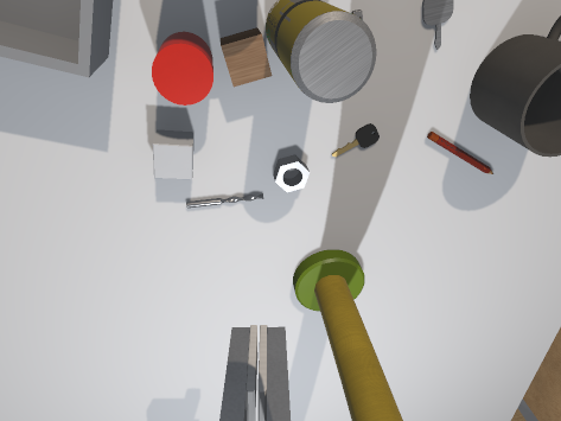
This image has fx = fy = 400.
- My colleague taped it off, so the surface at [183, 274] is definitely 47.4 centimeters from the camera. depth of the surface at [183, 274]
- 47.4 centimeters
